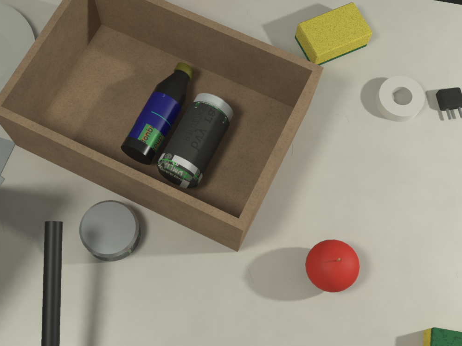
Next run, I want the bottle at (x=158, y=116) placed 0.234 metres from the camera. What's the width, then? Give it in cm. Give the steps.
Distance from the camera ~ 85.2 cm
Edge pixels: (146, 103), (175, 120)
Span in pixels = sqrt((175 - 146)**2 + (120 - 103)**2) = 34 px
Focal length ~ 570 px
True span = distance from the camera * span in pixels / focal length = 85.2 * 34 / 570 = 5.1 cm
